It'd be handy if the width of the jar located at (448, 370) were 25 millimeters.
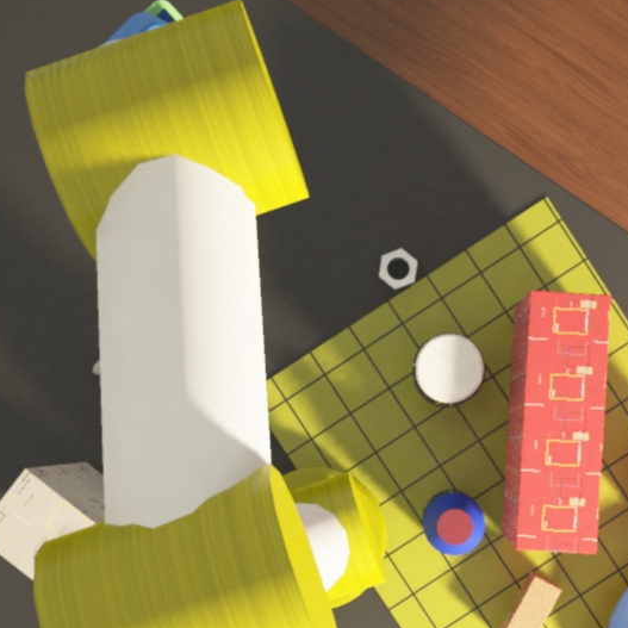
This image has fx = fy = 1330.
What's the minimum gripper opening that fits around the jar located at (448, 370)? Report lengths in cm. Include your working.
Distance from the camera ≈ 109.1 cm
Opposite edges: (412, 370), (484, 370)
Span in pixels = 484 - 412 = 72 px
Actual span = distance from the camera · span in pixels / focal length = 109.1 · 72 / 1330 = 5.9 cm
